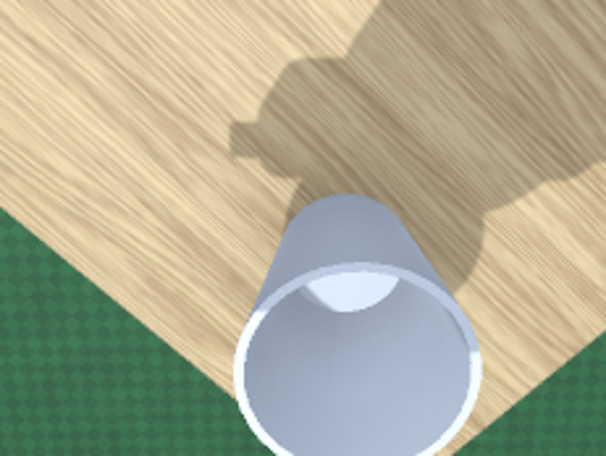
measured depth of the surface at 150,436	1454 mm
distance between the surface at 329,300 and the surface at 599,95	133 mm
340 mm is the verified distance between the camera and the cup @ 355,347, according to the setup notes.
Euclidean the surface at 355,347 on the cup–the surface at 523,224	85 mm
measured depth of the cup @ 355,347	340 mm
